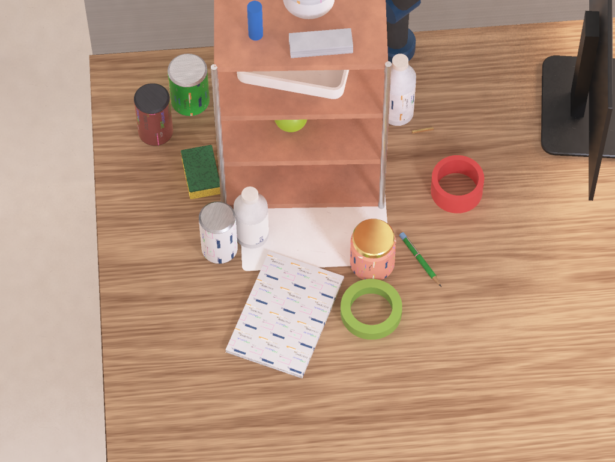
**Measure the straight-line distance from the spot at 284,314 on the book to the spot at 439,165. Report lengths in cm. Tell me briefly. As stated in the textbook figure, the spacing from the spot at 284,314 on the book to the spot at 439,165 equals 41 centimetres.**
It comes to 41 centimetres.

